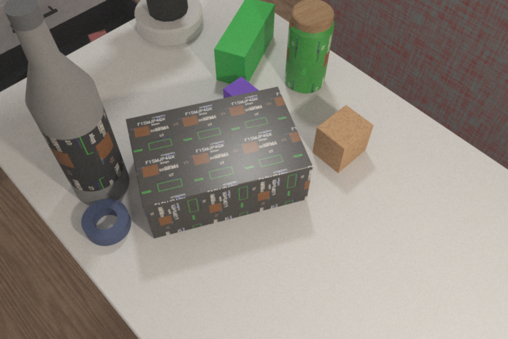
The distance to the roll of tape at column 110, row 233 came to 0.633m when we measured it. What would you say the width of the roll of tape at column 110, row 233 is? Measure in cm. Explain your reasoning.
Distance ≈ 63.3 cm (your figure)
Edge pixels: (85, 233), (128, 211)
Size in the image = √((128 − 85)² + (233 − 211)²) = 48 px
Focal length ≈ 500 px
Physical size = distance × size in the image ÷ focal length = 63.3 × 48 ÷ 500 = 6.1 cm
